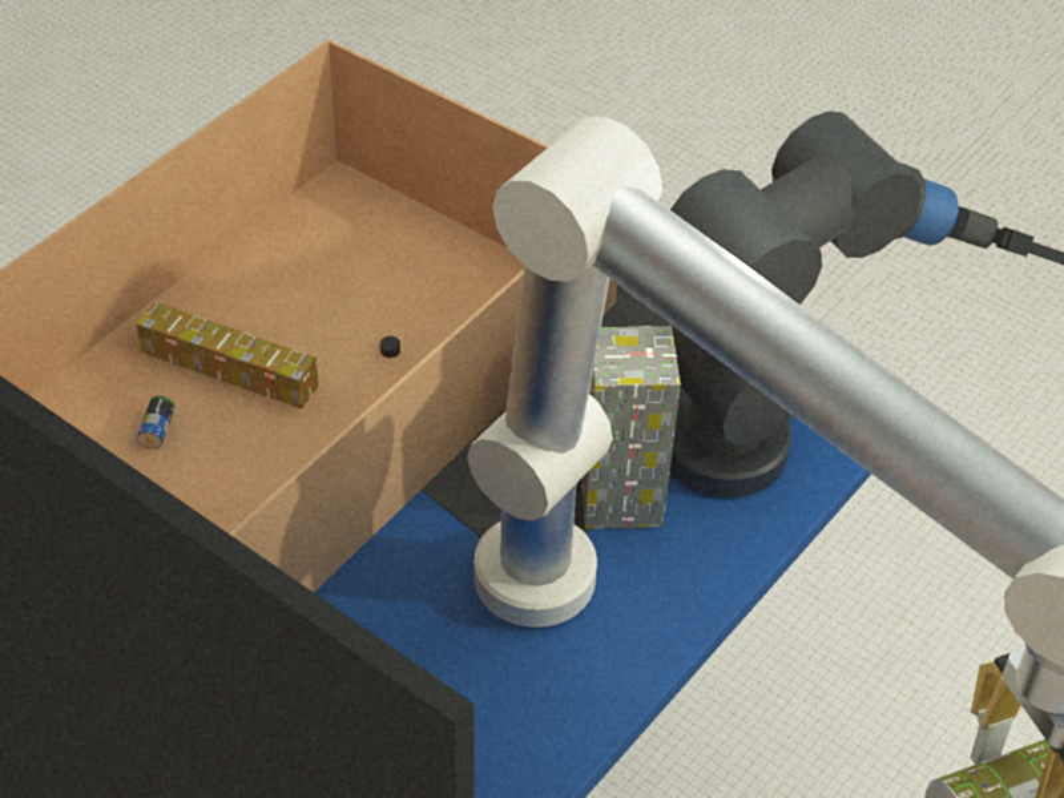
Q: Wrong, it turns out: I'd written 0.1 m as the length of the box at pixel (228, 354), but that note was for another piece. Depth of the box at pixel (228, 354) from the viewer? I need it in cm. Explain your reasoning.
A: True span: about 19.9 cm
Opposite edges: (138, 322), (317, 386)
Span in pixels = sqrt((317 - 138)^2 + (386 - 322)^2) = 190 px
Focal length: about 1800 px
Depth = focal length * true span / span in pixels = 1800 * 19.9 / 190 = 188.5 cm
